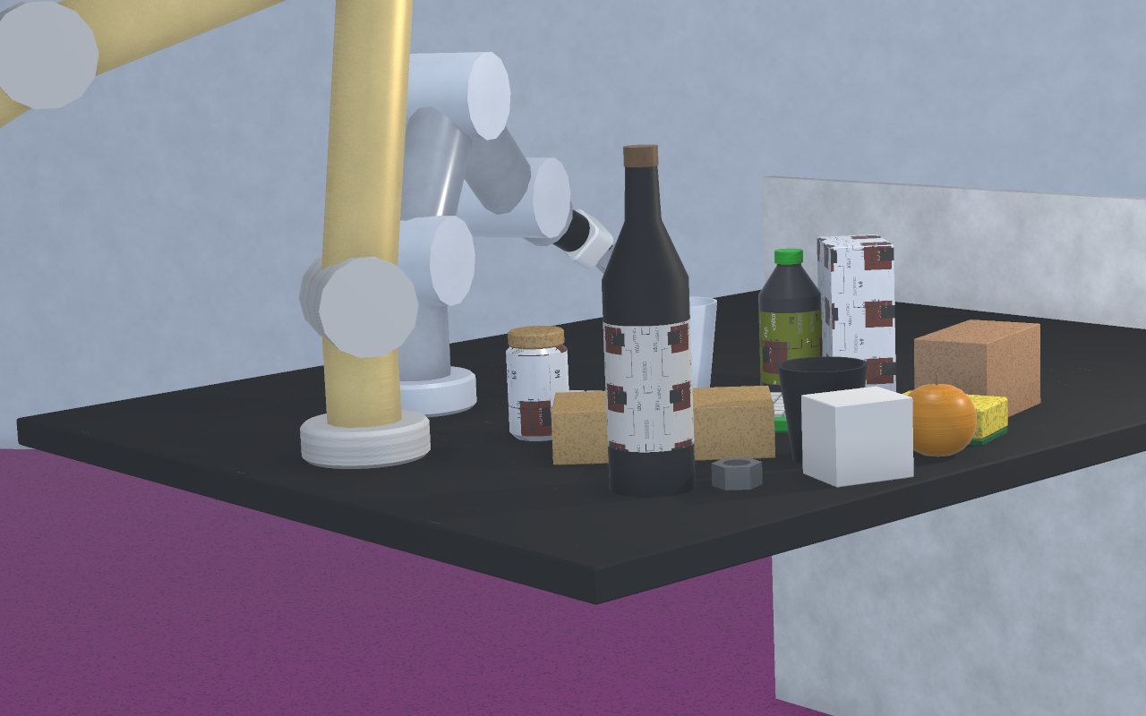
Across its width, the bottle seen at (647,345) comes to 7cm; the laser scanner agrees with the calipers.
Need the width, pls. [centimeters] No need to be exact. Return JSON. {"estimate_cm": 7}
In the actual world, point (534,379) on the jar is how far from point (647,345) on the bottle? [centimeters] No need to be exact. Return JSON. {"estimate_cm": 26}
